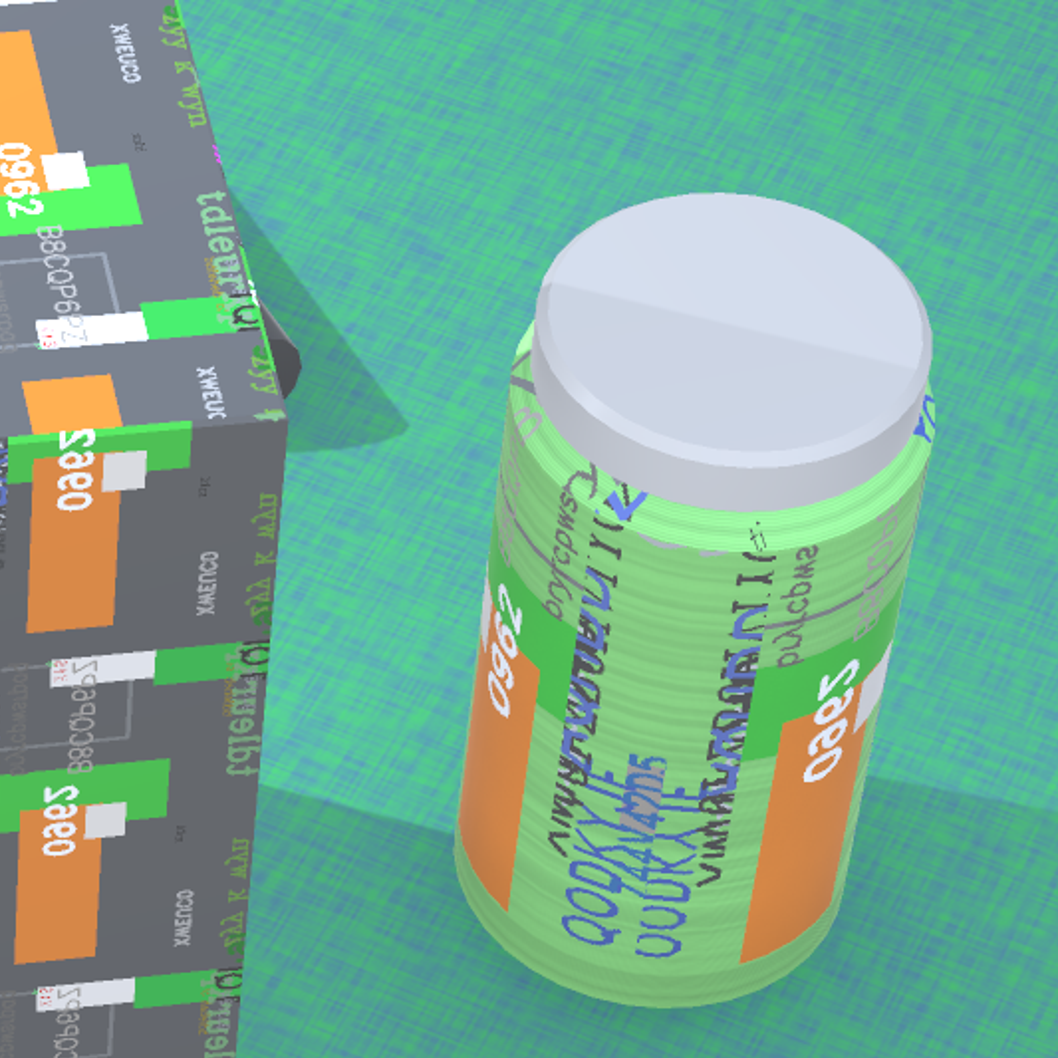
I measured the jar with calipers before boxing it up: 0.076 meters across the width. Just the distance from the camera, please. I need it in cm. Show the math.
Real size = 7.6 cm (from the question)
Opposite edges: (489, 559), (892, 640)
Size in the image = √((892 − 489)² + (640 − 559)²) = 411 px
Focal length ≈ 5760 px
Depth = focal length × real size / size in the image = 5760 × 7.6 / 411 = 106.5 cm
